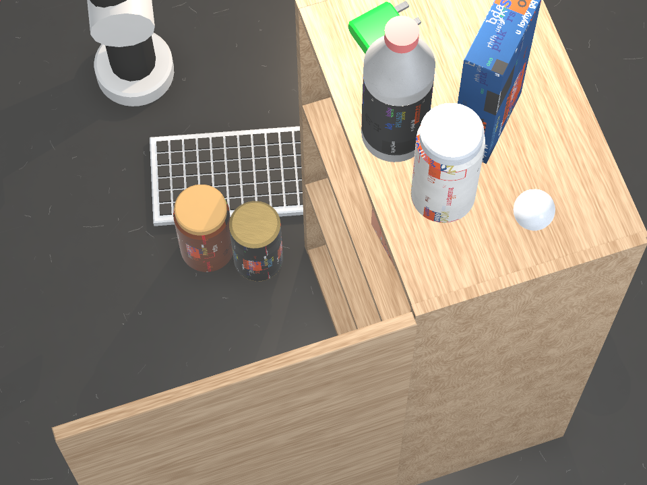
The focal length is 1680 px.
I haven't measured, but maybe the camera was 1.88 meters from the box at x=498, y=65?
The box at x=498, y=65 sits 1.46 meters from the camera.
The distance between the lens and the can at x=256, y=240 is 2.14 meters.
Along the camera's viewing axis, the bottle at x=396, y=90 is 1.49 meters out.
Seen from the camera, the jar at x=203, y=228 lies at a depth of 2.14 meters.
